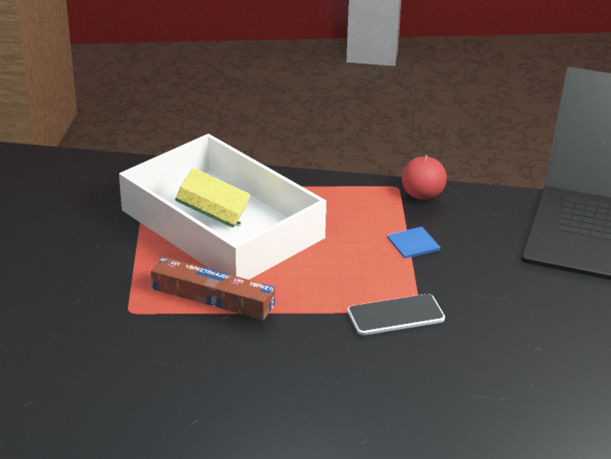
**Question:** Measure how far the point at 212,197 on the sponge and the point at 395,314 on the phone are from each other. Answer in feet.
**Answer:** 1.3

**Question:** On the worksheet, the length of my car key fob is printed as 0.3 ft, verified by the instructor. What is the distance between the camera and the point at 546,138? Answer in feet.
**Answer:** 13.2

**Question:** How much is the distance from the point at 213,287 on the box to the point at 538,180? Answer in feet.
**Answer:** 6.9

